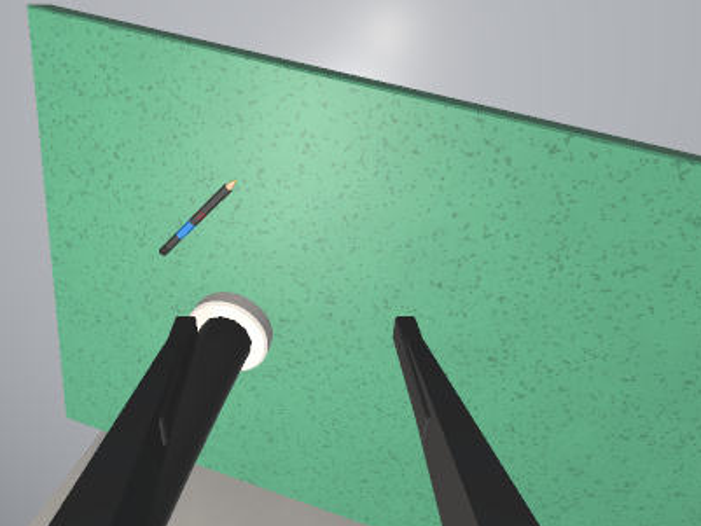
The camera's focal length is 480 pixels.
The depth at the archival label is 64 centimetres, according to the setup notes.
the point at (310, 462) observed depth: 59 centimetres
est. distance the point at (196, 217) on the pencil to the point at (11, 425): 195.3 centimetres
